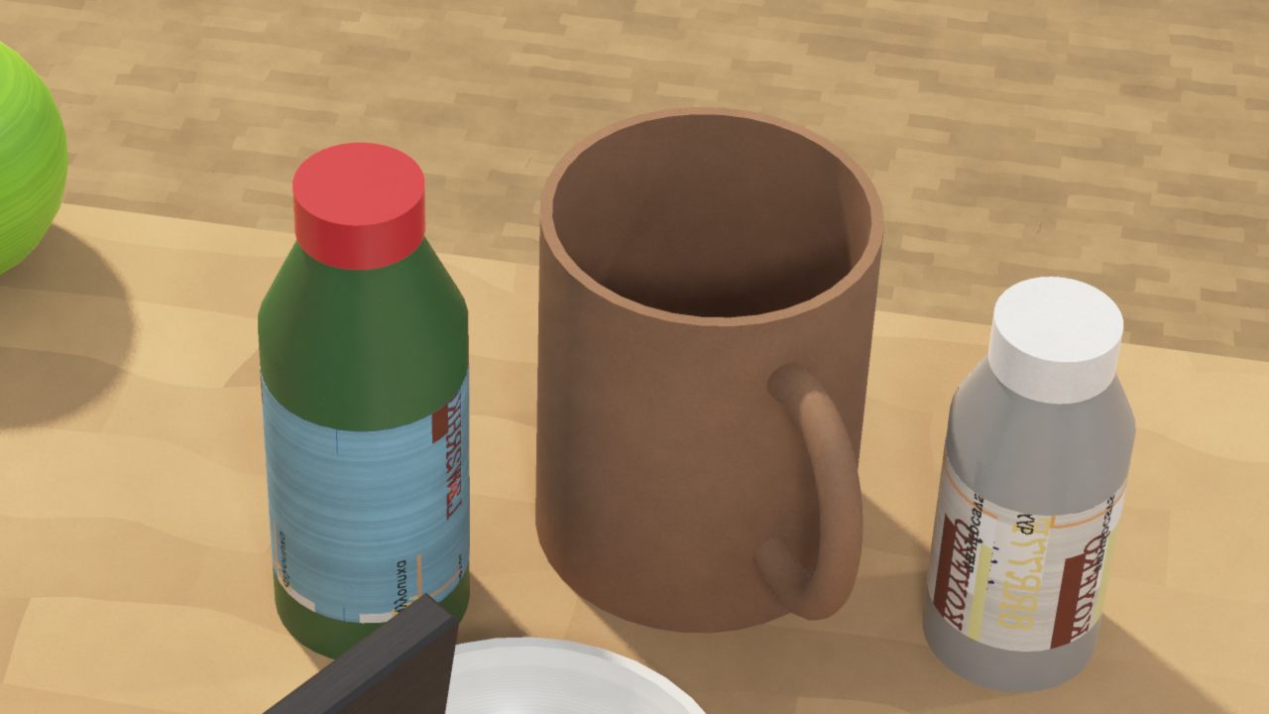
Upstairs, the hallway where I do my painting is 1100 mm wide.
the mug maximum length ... 132 mm
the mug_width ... 81 mm
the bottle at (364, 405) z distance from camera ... 740 mm
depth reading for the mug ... 757 mm
